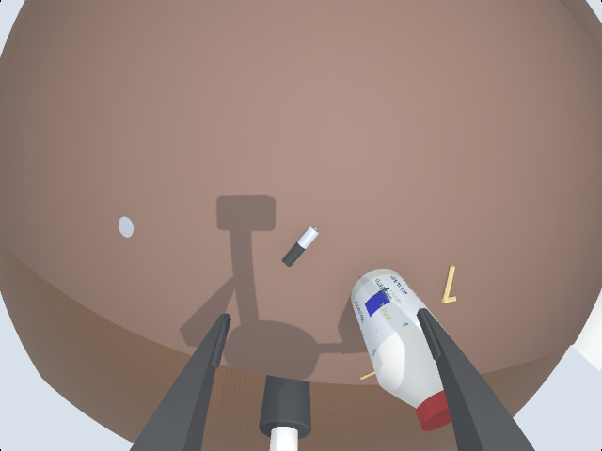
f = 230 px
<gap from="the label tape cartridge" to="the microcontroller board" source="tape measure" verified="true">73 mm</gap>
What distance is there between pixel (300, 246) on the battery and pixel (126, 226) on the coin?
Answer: Around 204 mm, point to point.
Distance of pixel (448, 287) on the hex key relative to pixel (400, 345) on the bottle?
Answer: About 152 mm, straight-line.
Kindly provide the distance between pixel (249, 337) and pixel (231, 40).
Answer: Close to 331 mm.
